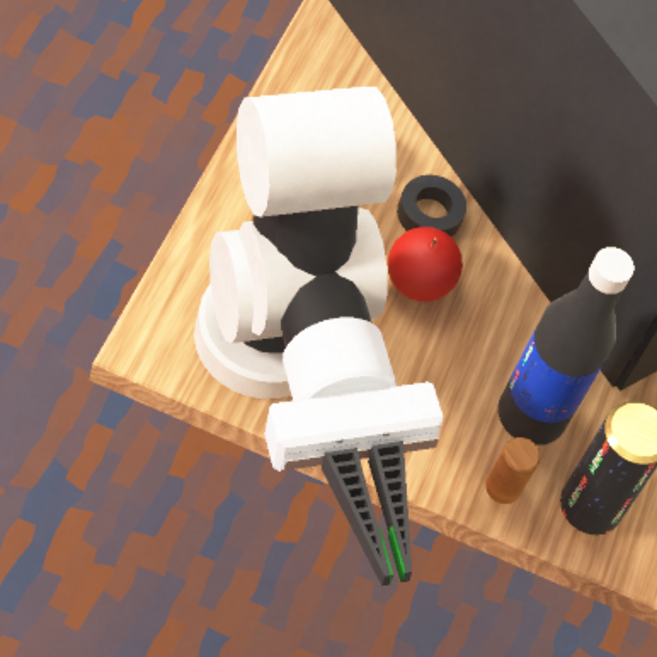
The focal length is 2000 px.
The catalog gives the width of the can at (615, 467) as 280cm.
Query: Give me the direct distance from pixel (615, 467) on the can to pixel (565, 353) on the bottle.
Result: 9cm
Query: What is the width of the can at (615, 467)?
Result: 280cm can't be right. It looks like about 5cm.
